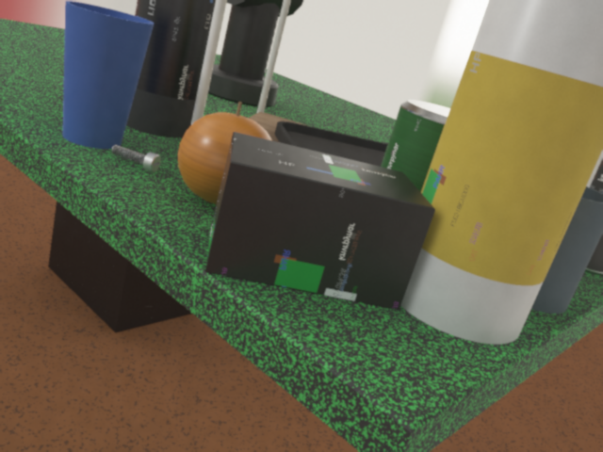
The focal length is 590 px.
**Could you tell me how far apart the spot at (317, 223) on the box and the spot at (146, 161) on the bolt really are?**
19.6 cm

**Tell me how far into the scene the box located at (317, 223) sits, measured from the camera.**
33.5 cm

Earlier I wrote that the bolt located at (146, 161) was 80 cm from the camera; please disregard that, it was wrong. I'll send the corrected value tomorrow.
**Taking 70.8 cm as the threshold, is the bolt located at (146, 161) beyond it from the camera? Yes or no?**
no

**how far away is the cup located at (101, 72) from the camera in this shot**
47.1 cm

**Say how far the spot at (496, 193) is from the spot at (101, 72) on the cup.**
32.1 cm

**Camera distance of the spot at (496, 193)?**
32.1 cm

